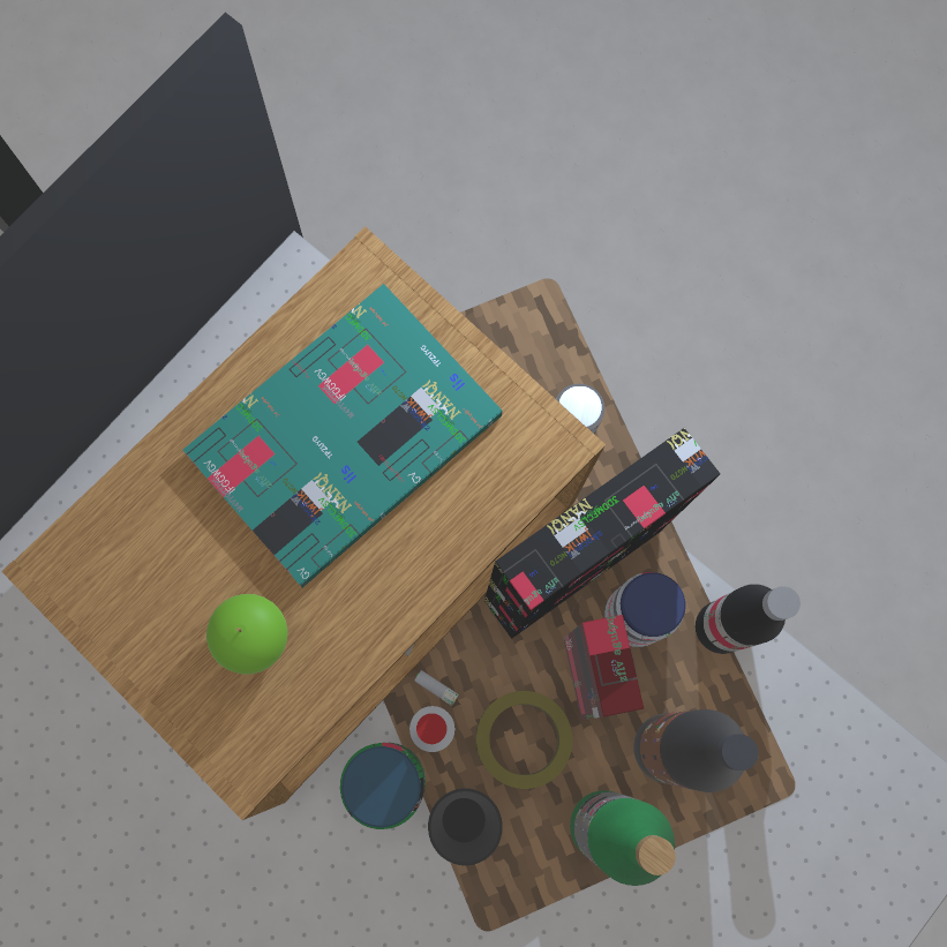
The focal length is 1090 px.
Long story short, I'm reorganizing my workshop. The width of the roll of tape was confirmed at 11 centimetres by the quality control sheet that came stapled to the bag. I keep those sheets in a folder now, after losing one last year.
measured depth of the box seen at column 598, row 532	103 centimetres
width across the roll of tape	11 centimetres
